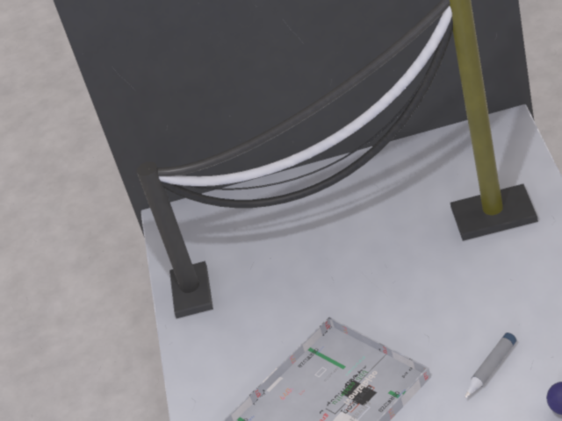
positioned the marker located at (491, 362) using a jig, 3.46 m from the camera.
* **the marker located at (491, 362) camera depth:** 3.46 m
